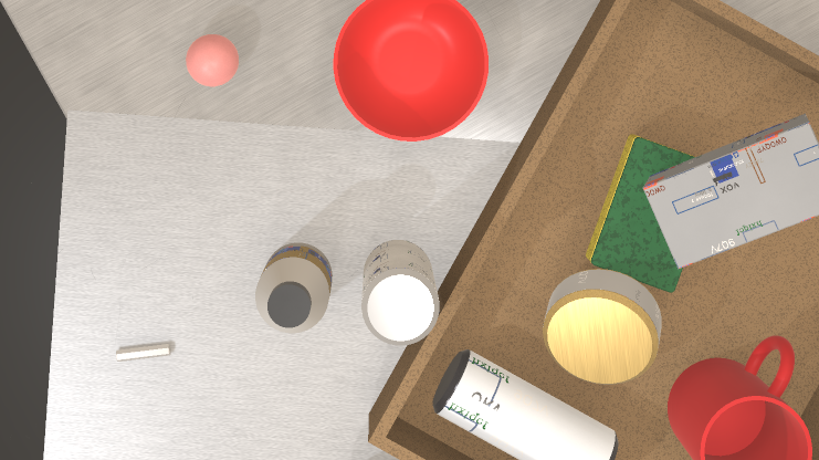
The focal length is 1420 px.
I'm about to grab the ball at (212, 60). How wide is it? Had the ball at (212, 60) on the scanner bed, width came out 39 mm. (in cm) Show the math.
Real size = 3.9 cm, as given
So the width is 3.9 cm.
